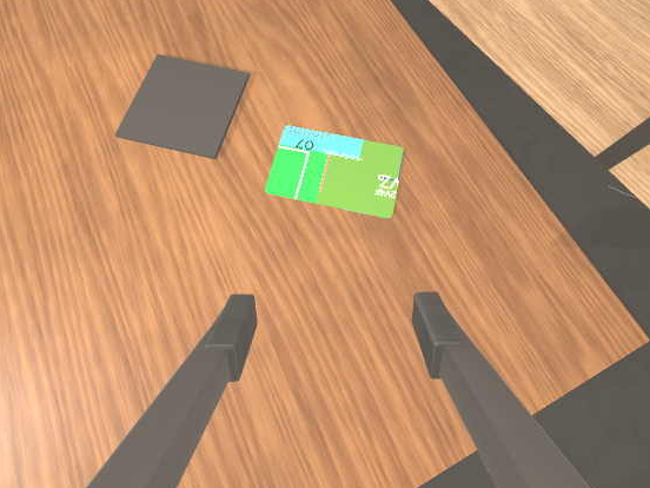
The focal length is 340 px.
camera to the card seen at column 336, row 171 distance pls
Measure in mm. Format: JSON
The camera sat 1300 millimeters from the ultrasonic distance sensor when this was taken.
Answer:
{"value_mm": 226}
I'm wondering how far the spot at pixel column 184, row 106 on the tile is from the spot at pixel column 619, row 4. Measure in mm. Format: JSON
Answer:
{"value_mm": 2022}
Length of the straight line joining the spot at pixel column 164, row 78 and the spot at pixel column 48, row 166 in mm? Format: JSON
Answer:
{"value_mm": 100}
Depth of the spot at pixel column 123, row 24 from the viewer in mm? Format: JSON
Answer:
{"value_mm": 269}
